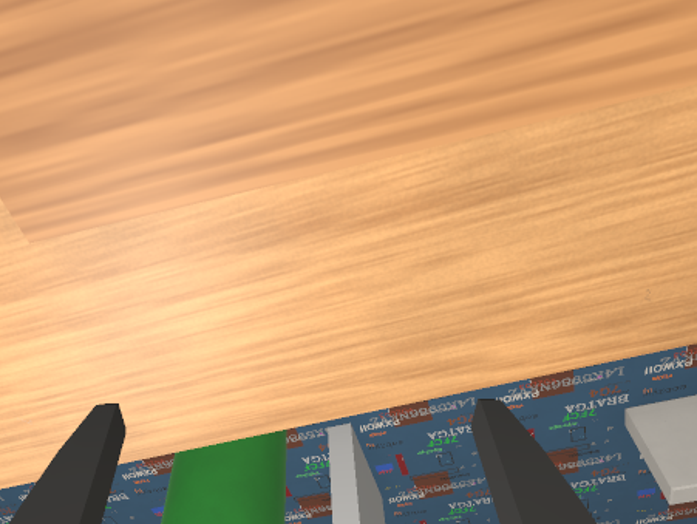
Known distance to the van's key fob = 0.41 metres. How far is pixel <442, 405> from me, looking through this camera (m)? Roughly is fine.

In camera coordinates, pixel <442, 405> has a depth of 1.41 metres.

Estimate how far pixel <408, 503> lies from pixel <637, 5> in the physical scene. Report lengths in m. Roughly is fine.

The straight-line distance between pixel <637, 5> and pixel <408, 503> is 1.71 metres.

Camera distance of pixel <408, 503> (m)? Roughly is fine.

Measured from the camera, pixel <408, 503> is 1.64 metres away.

